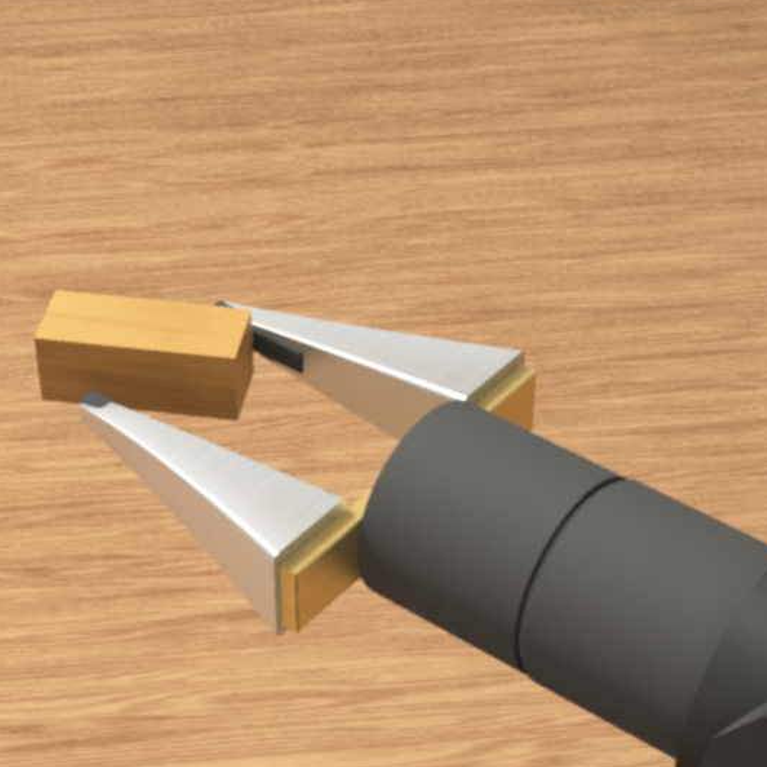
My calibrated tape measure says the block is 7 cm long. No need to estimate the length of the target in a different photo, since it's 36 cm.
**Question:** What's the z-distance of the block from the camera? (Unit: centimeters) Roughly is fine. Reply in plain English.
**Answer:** The block sits 71 cm from the camera.

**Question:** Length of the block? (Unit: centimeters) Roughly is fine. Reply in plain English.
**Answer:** The true length of the block, not its pixel size, is 7 cm.

